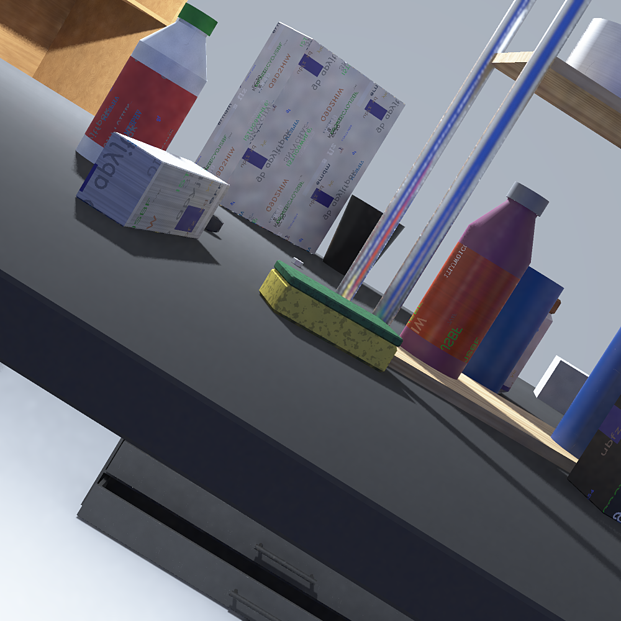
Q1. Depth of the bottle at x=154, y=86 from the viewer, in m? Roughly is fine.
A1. 1.09 m.

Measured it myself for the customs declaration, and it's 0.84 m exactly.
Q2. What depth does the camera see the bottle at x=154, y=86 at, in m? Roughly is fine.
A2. 0.84 m.

